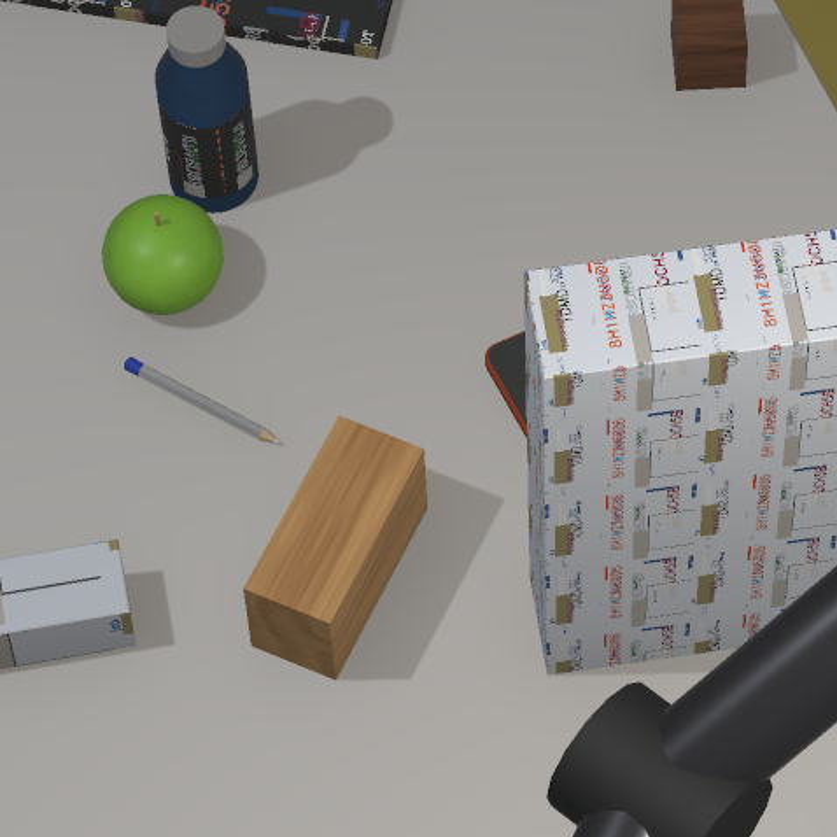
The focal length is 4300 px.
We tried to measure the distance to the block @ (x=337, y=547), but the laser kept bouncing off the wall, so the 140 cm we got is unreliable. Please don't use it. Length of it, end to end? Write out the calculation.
Depth: about 218.6 cm
Edges: (278, 655), (394, 437)
Size in the image = sqrt((394 - 278)^2 + (655 - 437)^2) = 247 px
Physical size = depth * size in the image / focal length = 218.6 * 247 / 4300 = 12.6 cm
